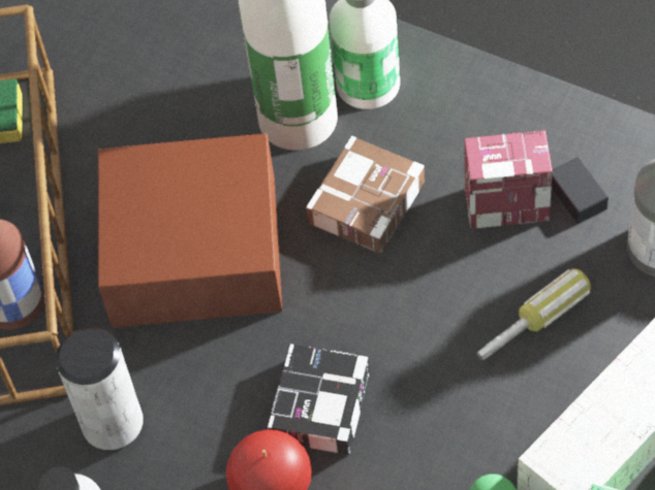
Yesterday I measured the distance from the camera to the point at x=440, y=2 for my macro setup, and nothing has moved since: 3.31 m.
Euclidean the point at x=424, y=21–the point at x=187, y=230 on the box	1.36 m
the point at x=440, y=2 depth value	3.31 m
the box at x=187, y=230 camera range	2.02 m
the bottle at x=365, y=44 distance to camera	2.09 m
